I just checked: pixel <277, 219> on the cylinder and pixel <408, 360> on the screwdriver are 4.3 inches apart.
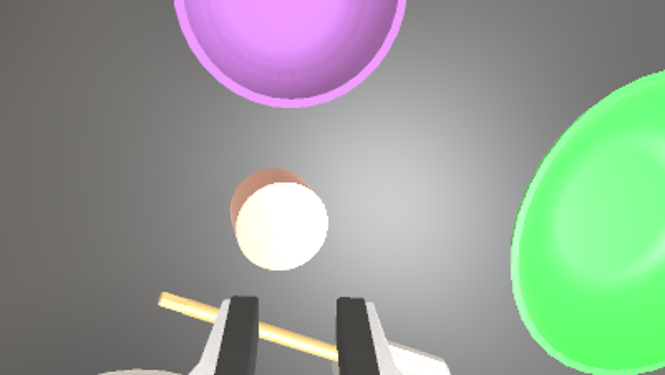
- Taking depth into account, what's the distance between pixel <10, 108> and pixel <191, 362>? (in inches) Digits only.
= 6.1
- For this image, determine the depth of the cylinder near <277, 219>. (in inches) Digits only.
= 9.7
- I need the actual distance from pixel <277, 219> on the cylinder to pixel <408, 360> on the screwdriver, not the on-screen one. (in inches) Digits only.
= 4.3
